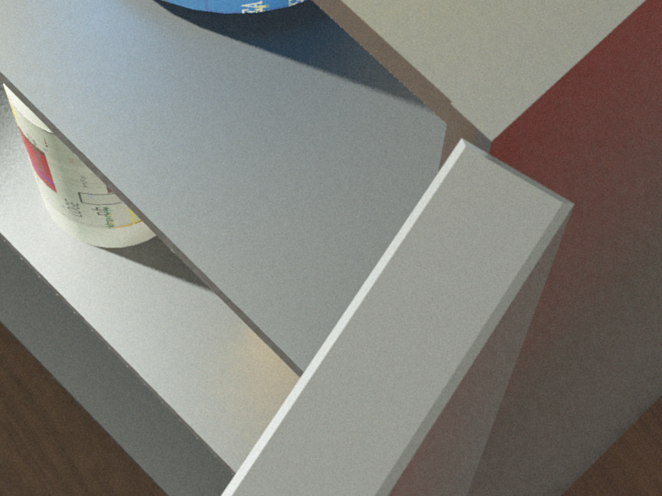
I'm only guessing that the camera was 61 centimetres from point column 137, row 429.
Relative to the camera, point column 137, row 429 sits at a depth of 66 centimetres.
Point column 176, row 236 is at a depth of 35.9 centimetres.
